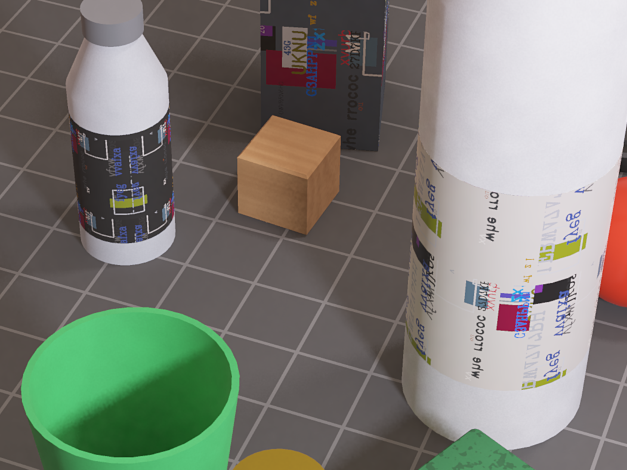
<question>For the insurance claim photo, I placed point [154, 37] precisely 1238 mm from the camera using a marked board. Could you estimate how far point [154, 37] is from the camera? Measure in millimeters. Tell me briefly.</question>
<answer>It's 1238 mm, as stated.</answer>
